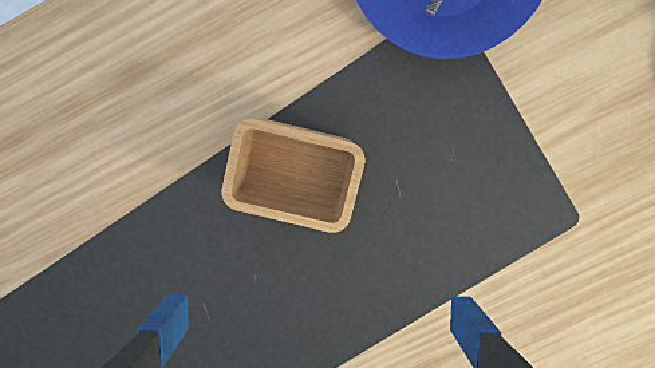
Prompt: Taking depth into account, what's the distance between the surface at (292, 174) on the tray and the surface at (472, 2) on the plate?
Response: 18.9 cm

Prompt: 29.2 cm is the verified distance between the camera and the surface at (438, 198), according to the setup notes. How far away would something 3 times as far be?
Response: 87.6 cm

